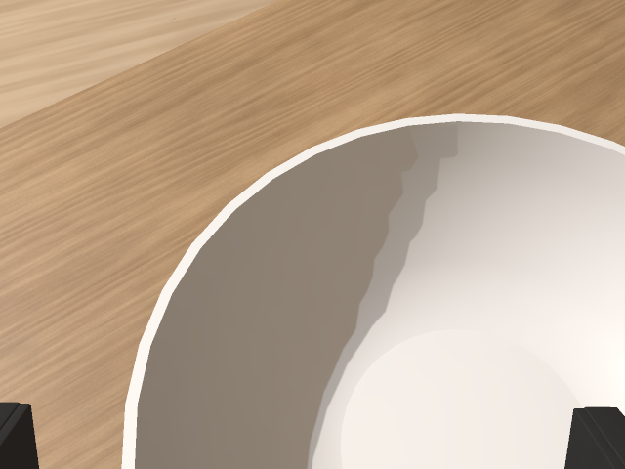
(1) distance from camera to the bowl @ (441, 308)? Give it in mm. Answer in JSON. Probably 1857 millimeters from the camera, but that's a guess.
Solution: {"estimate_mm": 222}
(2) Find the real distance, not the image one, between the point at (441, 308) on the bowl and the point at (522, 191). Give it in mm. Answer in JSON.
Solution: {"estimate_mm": 46}
